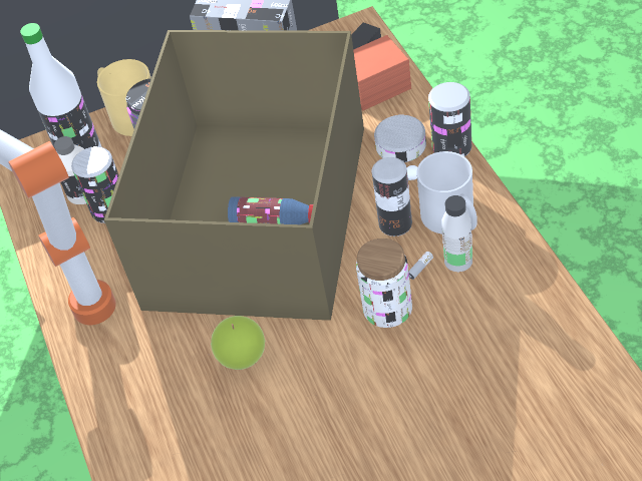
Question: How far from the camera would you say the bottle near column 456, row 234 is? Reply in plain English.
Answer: The depth is 1.76 m.

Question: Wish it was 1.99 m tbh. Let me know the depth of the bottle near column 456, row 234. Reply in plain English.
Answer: It's about 1.76 m away.

